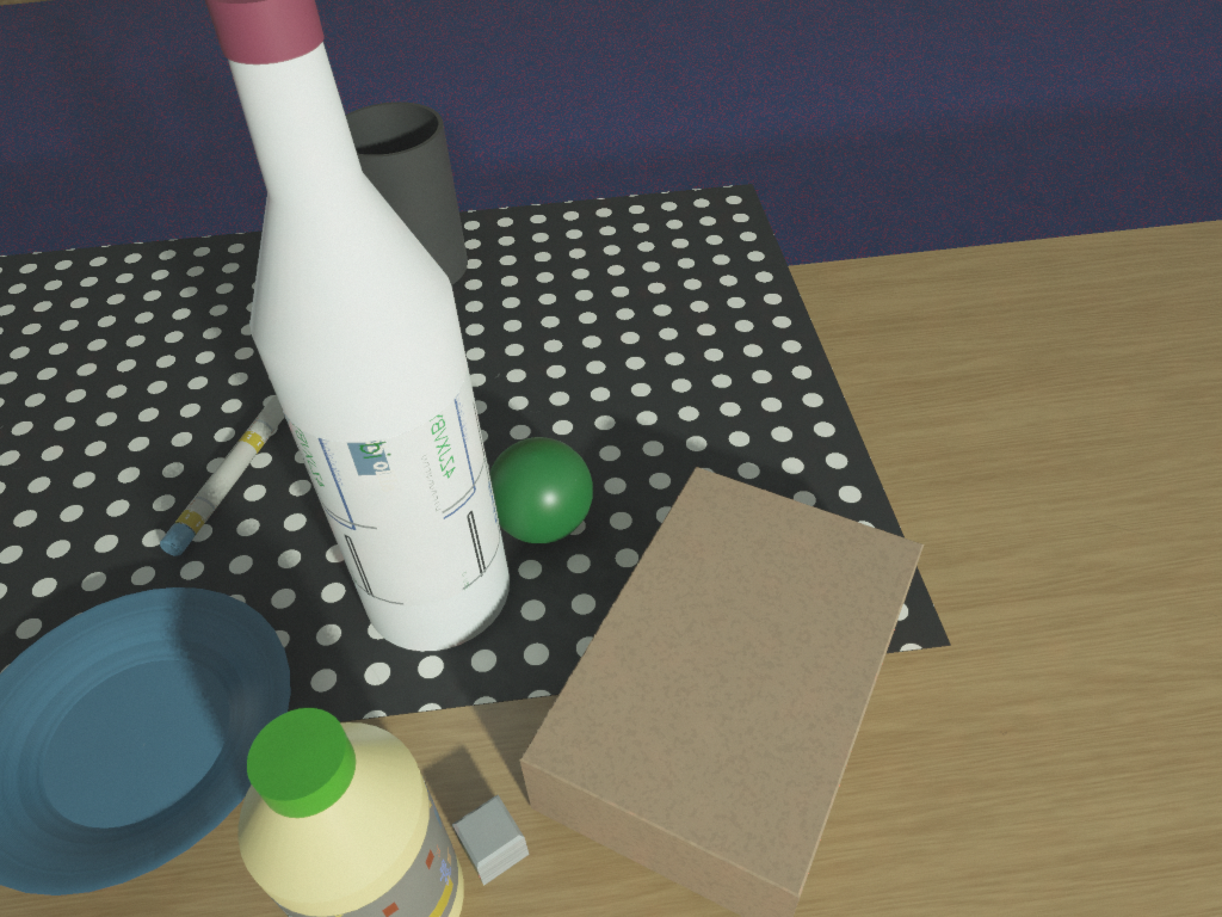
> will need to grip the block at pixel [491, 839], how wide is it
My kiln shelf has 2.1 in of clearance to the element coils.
0.9 in
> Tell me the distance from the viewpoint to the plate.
16.8 in
